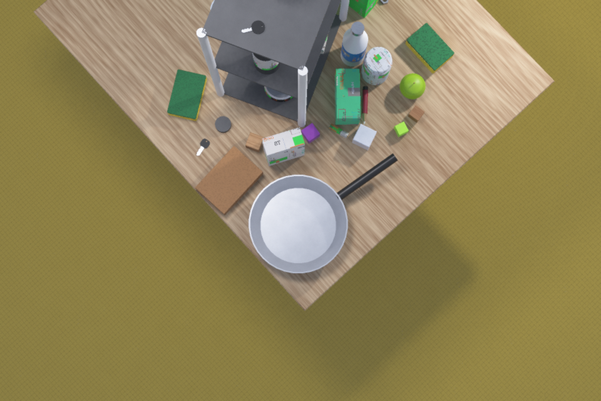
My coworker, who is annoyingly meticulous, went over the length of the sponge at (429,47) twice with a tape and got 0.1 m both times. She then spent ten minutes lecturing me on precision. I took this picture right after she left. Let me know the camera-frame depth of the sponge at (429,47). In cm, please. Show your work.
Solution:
Physical size ≈ 10.0 cm (as stated)
Edges: (415, 32), (444, 63)
Size in pixels = √((444 − 415)² + (63 − 32)²) = 42 px
Focal length ≈ 1020 px
Depth = focal length × physical size / size in pixels = 1020 × 10.0 / 42 = 242.9 cm
